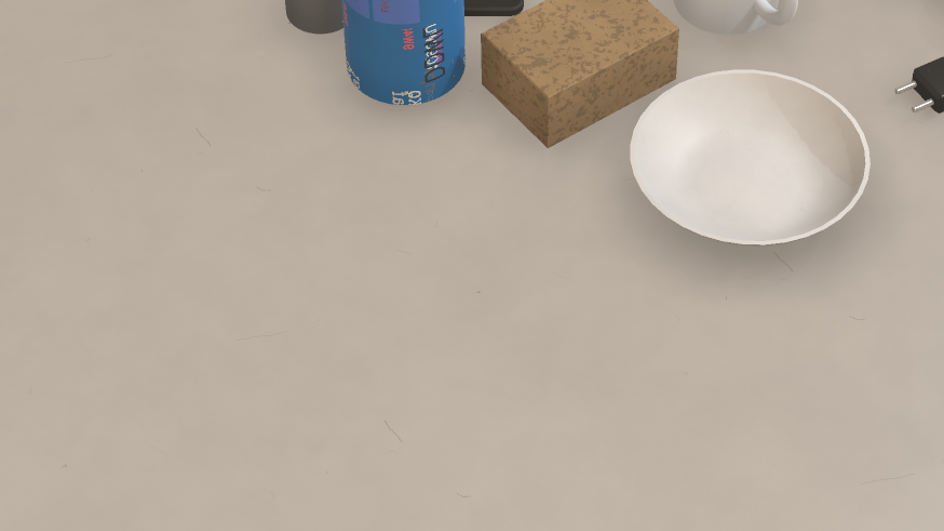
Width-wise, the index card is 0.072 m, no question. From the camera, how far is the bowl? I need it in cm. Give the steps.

Real size ≈ 14.9 cm
Edge pixels: (631, 157), (868, 157)
Size in pixels = 868 − 631 = 237 px
Focal length ≈ 2440 px
Depth = focal length × real size ÷ size in pixels = 2440 × 14.9 ÷ 237 = 153.4 cm
